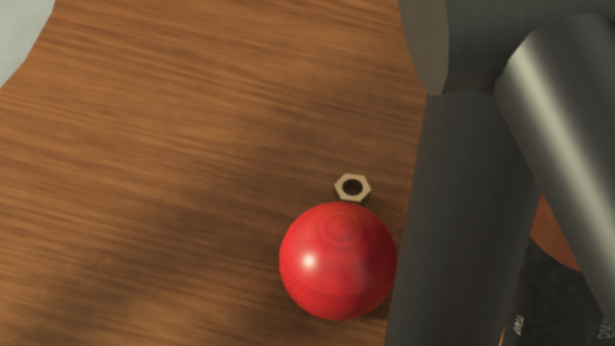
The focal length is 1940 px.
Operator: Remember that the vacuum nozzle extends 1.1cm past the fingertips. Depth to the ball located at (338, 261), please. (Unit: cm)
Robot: 106.3cm from the camera.
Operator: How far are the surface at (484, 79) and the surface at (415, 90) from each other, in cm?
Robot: My estimate is 57.3cm.
